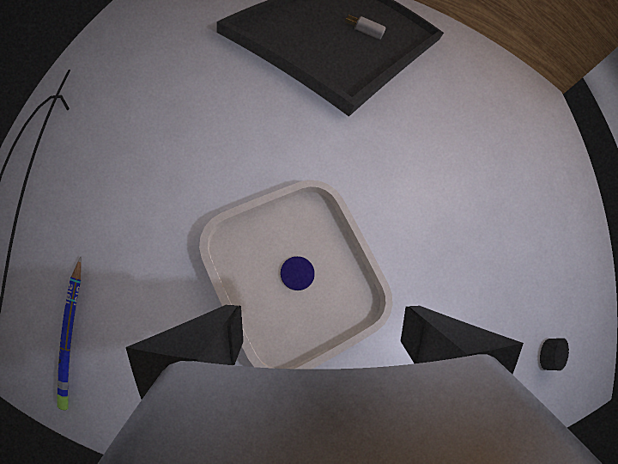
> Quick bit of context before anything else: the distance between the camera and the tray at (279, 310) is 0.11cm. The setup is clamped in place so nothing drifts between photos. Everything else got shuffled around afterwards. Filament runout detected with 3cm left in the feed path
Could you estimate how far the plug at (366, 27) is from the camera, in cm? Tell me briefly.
Somewhere near 29.6cm.
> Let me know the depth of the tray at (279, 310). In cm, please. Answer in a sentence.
It looks closer to 19.2cm, so I'd double-check that 0.11cm.
